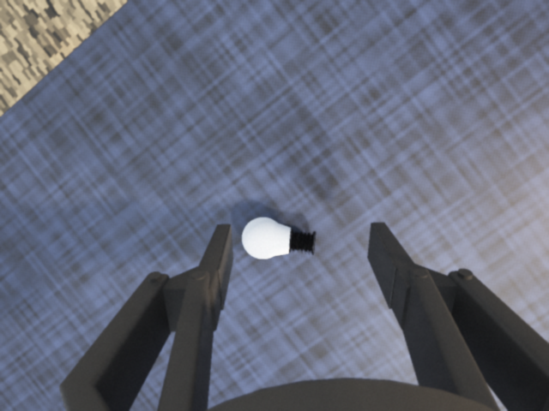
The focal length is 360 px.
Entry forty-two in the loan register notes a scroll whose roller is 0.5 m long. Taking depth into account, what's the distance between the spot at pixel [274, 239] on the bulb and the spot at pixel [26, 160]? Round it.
0.16 m.

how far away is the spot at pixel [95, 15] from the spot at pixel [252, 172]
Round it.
1.09 m.

